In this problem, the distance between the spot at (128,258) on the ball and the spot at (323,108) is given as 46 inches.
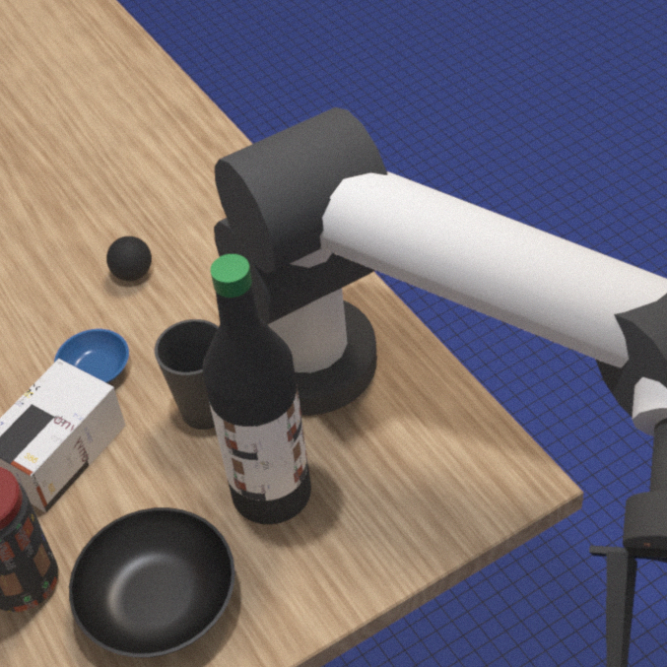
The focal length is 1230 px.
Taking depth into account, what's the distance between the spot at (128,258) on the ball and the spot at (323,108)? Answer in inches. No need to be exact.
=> 46
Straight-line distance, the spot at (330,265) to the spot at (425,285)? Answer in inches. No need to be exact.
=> 4
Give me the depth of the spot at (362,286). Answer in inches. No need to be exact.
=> 44
